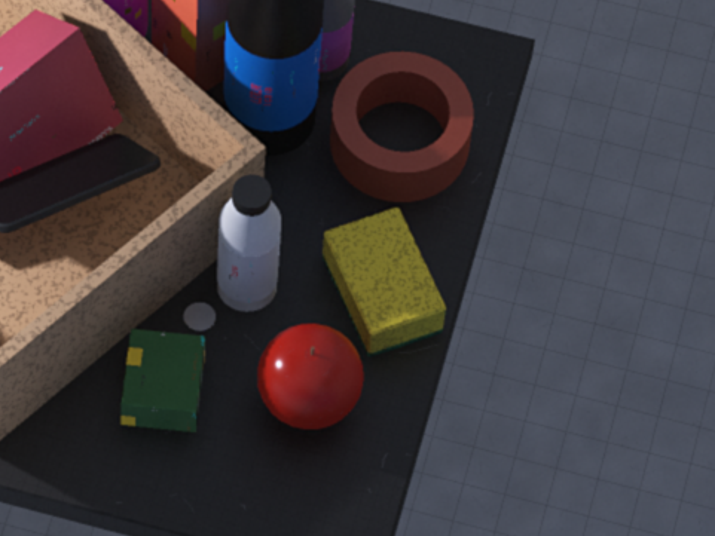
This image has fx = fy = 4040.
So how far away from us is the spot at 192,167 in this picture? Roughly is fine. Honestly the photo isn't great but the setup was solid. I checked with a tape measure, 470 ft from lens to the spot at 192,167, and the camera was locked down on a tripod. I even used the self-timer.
It looks closer to 11 ft, so I'd double-check that 470 ft.
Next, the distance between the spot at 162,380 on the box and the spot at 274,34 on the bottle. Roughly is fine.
1 ft
